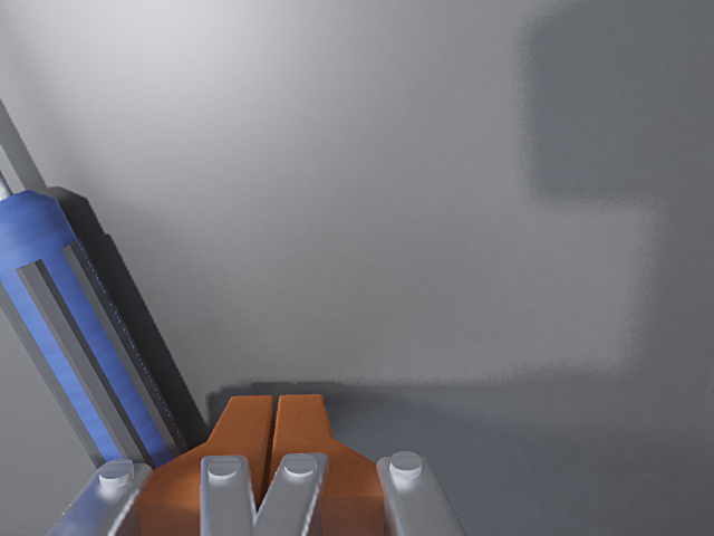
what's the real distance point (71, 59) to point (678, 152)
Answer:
0.1 meters
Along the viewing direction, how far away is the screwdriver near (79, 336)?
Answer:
0.099 meters
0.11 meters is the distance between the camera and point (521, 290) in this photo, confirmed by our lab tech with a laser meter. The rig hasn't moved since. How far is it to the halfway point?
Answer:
0.055 meters
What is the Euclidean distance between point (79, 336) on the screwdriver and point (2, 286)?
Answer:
0.014 meters
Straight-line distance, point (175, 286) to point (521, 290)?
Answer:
0.062 meters
